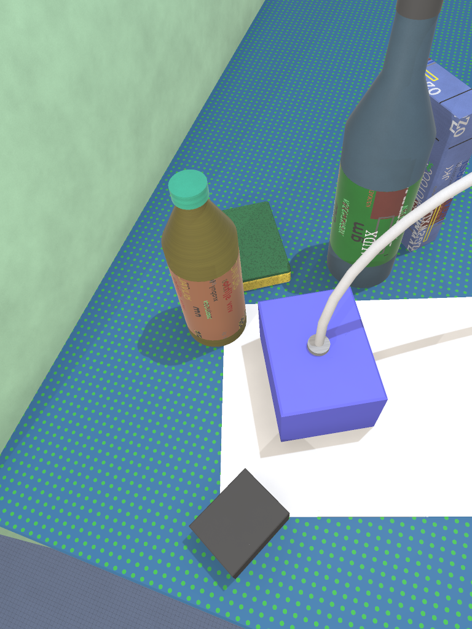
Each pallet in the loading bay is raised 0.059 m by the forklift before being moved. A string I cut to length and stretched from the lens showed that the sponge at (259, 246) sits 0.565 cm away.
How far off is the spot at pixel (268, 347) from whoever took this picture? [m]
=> ~0.438 m.
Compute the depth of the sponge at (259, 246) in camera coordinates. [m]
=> About 0.565 m, going by the photo. Is 0.565 cm a typo?
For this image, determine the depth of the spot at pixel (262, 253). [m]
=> ~0.559 m.
